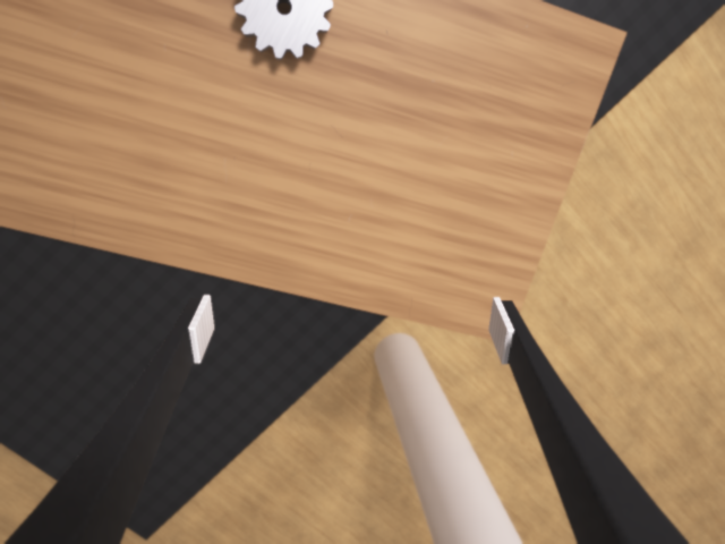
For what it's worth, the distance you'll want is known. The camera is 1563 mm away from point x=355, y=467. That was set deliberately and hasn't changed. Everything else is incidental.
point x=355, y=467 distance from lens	1563 mm.
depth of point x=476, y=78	463 mm.
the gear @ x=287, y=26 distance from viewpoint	415 mm.
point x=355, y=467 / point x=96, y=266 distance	1240 mm.
